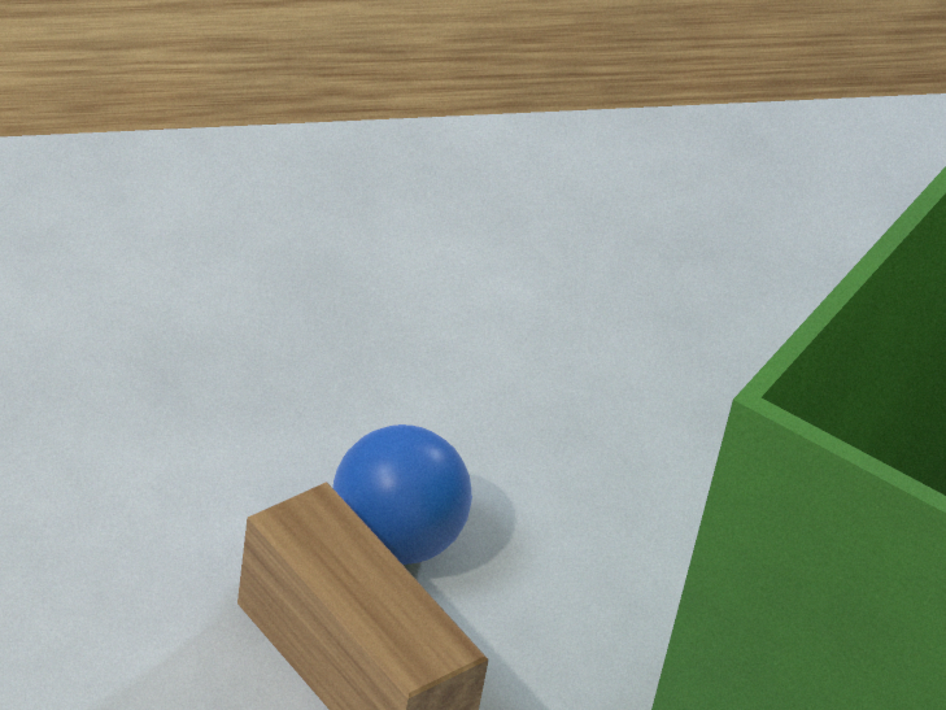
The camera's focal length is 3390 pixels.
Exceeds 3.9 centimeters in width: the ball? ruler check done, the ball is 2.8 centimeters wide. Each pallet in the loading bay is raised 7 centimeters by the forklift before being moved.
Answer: no
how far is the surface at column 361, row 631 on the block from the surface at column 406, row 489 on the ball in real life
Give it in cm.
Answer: 4.2
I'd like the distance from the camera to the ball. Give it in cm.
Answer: 69
